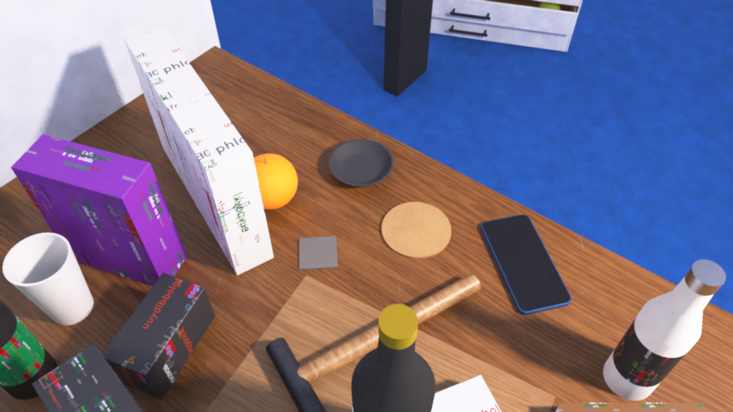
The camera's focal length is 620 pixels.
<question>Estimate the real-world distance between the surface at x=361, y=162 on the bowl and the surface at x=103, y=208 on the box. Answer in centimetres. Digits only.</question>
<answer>40.3</answer>
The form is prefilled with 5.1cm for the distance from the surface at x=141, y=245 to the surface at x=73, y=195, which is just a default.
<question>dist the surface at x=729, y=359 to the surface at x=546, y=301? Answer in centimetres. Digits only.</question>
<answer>23.1</answer>
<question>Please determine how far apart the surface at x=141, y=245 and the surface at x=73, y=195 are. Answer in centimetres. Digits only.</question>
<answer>9.7</answer>
